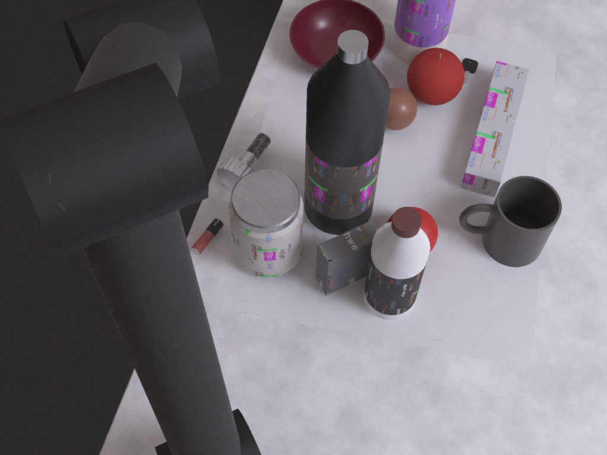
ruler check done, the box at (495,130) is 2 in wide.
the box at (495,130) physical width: 2 in
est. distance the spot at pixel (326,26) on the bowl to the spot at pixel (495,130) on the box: 13 in
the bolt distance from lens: 49.3 in
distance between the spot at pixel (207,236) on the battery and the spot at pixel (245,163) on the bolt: 4.7 in
